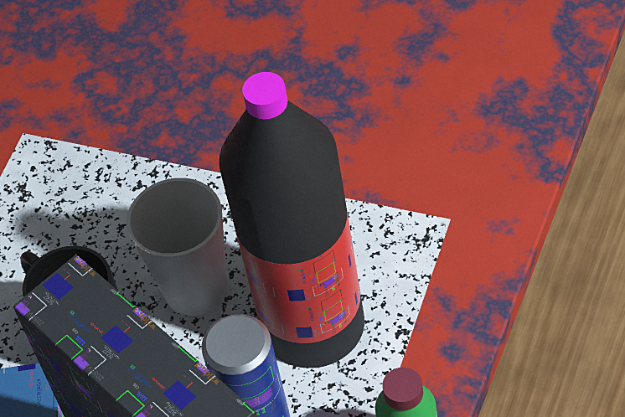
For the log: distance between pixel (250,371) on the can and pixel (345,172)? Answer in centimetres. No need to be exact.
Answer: 31 centimeters.
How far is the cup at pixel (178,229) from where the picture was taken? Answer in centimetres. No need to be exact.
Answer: 148 centimeters.
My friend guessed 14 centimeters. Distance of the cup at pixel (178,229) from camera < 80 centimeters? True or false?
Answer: False.
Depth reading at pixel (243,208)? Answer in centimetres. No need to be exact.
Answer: 128 centimeters.
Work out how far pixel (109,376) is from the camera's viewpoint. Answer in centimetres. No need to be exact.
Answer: 110 centimeters.
